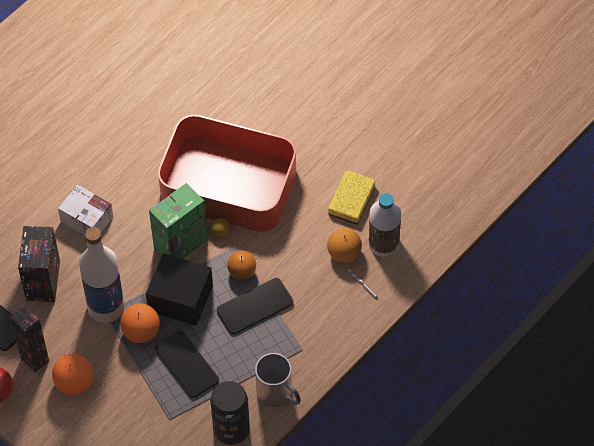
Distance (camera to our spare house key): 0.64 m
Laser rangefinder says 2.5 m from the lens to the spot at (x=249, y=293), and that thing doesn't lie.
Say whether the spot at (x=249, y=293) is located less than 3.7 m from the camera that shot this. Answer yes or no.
yes
